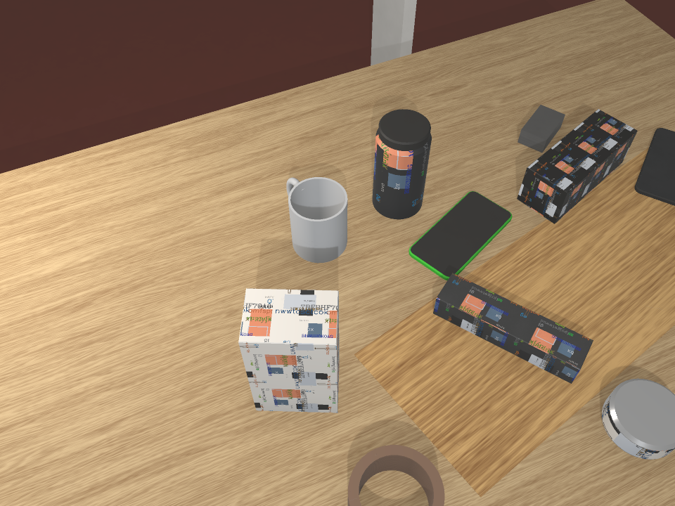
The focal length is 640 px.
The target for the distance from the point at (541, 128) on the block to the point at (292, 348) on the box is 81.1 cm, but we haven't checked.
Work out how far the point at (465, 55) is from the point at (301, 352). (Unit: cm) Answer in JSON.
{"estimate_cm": 74.5}
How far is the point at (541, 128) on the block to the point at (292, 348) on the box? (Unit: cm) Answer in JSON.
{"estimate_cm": 59.5}
